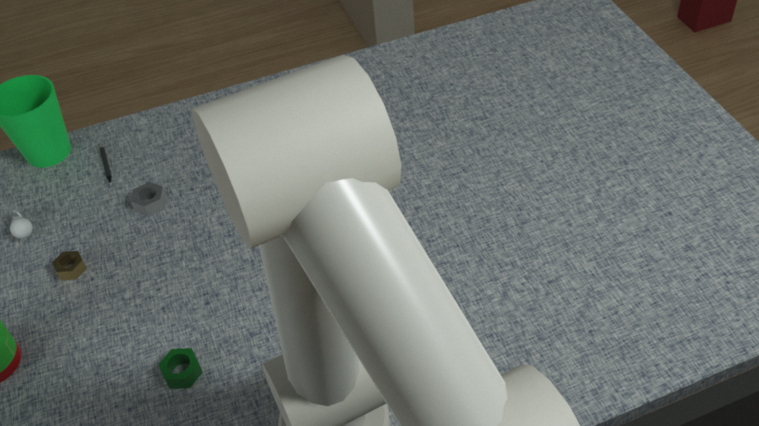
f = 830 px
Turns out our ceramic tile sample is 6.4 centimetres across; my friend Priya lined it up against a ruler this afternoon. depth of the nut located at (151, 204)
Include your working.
Physical size ≈ 4.3 cm
Edges: (132, 206), (164, 192)
Size in the image = sqrt((164 - 132)^2 + (206 - 192)^2) = 35 px
Distance from the camera = focal length * physical size / size in the image = 830 * 4.3 / 35 = 102.0 cm
